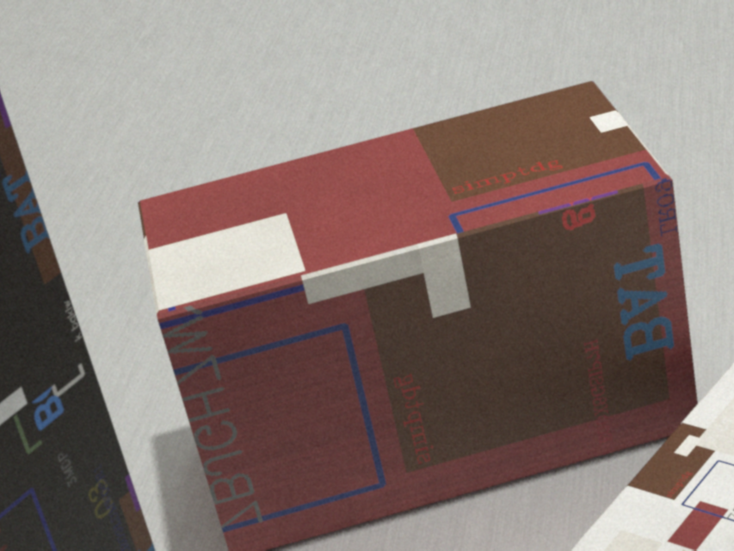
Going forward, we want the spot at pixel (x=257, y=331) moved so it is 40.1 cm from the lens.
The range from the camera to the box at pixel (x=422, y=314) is 40.3 cm.
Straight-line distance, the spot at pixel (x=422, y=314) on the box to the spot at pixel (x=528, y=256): 2.9 cm.
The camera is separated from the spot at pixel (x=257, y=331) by 39.6 cm.
